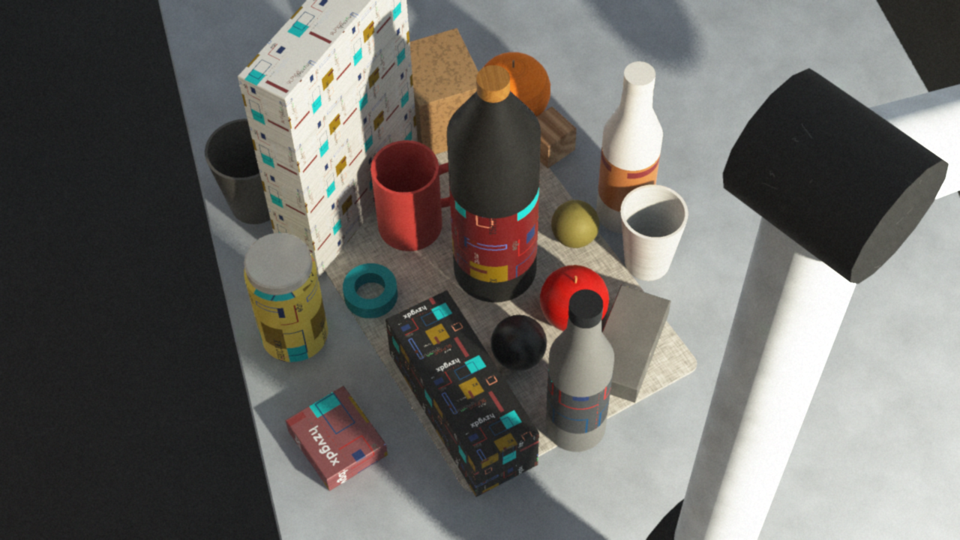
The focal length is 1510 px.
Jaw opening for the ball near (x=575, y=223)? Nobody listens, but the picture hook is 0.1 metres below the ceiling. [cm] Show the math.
Depth: about 158.7 cm
Edges: (553, 234), (596, 213)
Apparent size = sqrt((596 - 553)^2 + (234 - 213)^2) = 48 px
Physical size = depth * apparent size / focal length = 158.7 * 48 / 1510 = 5.0 cm
